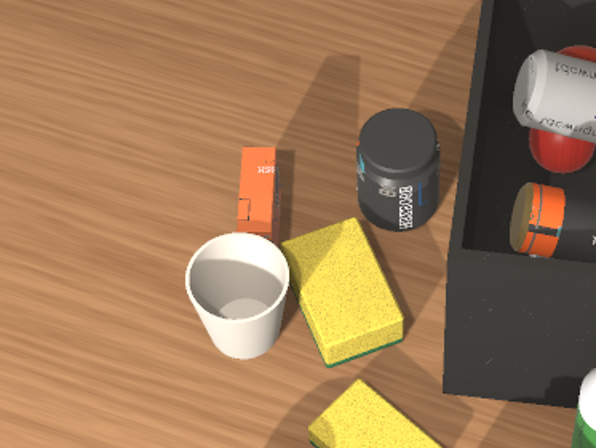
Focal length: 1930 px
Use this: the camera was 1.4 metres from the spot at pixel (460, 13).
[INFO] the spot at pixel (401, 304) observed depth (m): 1.3
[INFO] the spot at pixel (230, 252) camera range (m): 1.2
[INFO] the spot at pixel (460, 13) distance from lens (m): 1.4
